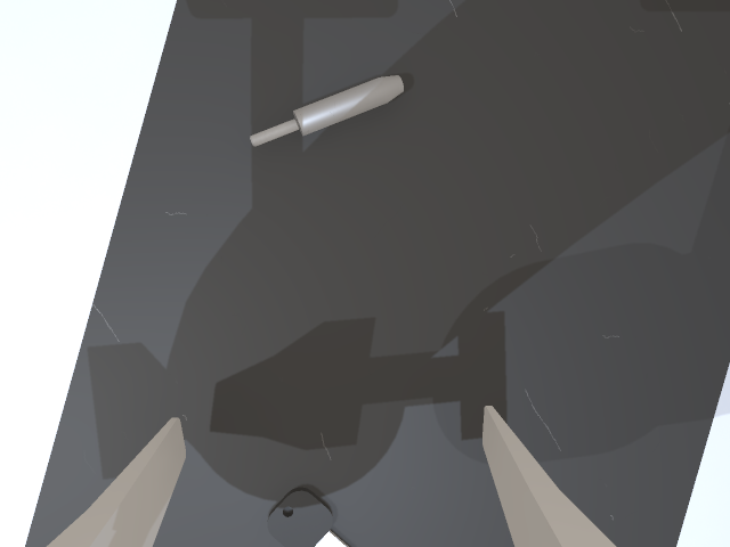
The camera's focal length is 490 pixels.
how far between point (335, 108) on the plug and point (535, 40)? That's roughly 8.5cm.
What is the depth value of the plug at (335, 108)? Roughly 17.4cm.
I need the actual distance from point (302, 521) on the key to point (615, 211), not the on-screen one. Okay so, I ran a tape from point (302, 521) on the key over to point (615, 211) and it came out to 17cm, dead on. It comes to 17cm.
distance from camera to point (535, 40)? It's 18.9cm away.
